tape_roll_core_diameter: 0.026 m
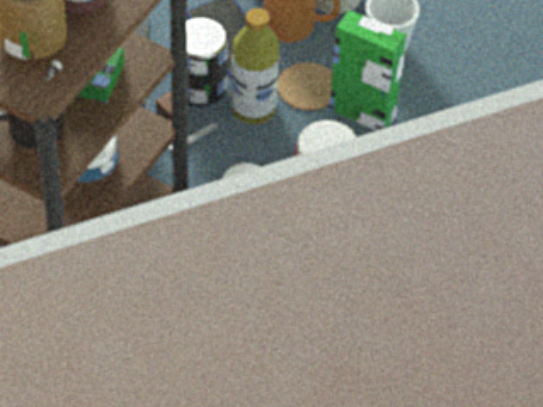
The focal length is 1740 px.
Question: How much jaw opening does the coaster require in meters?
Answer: My estimate is 0.07 m.

